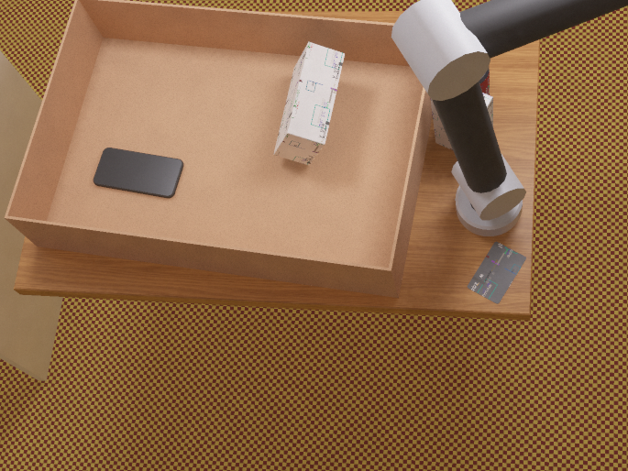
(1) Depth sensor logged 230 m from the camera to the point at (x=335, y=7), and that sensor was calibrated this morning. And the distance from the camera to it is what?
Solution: Roughly 2.51 m. The 230 m figure must have the wrong number or unit.
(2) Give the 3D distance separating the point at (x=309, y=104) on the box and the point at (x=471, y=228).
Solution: 0.31 m
